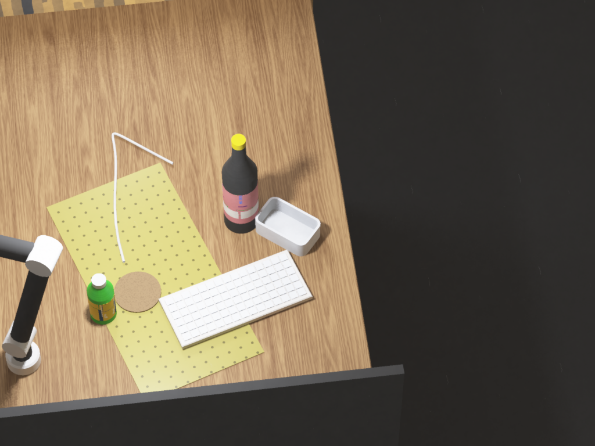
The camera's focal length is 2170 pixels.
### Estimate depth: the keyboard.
Approximately 15.2 ft

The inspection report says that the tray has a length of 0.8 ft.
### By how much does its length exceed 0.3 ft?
0.5 ft

